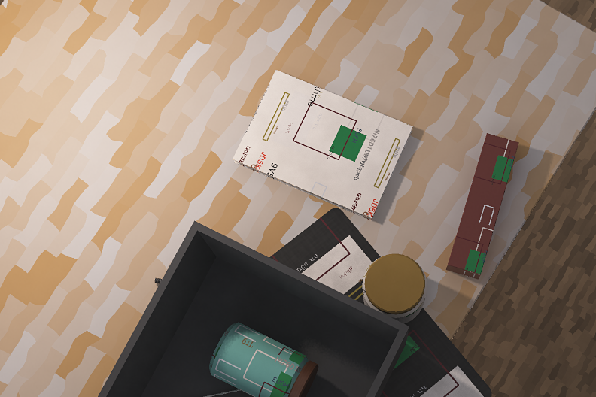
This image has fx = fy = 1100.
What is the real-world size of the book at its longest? 0.21m
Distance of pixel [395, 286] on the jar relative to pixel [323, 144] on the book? 0.25m
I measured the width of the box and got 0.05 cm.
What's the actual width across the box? That 0.05 cm doesn't fit this picture. I'd estimate 0.05m.
